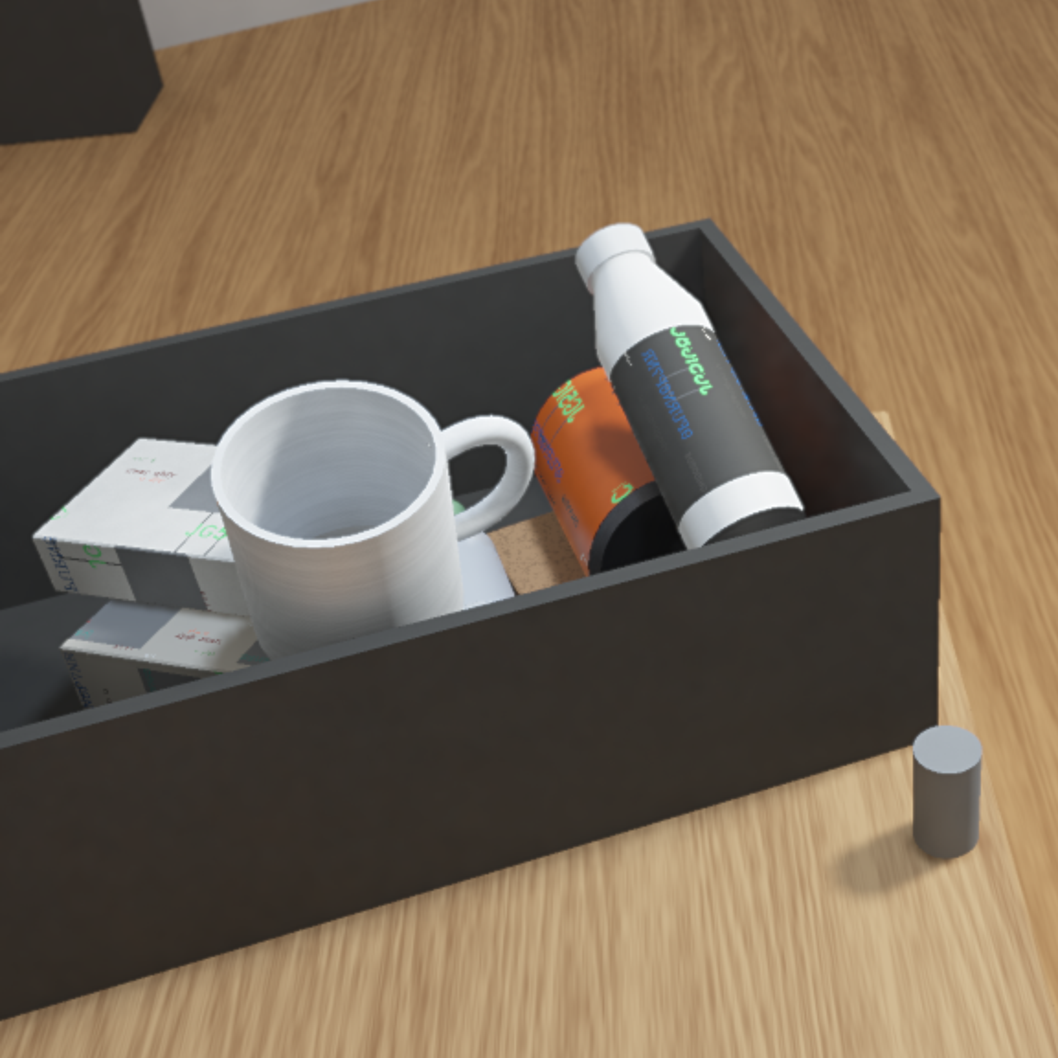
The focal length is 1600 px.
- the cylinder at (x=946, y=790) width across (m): 0.024
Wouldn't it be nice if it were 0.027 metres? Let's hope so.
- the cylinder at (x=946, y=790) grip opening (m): 0.024
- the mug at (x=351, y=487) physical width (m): 0.116
